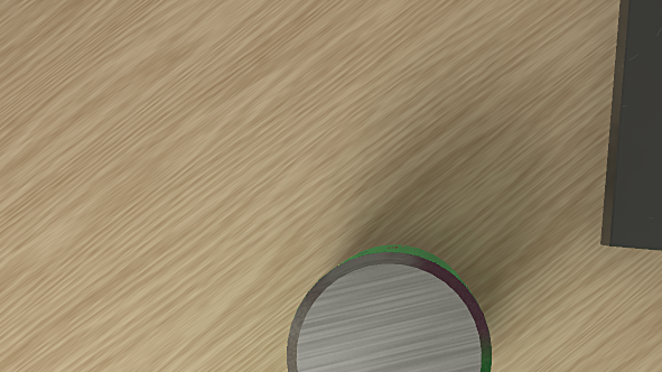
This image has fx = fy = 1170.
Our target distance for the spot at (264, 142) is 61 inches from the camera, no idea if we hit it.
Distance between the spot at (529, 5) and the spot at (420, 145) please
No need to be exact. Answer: 3 inches
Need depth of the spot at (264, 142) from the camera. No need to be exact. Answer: 21 inches
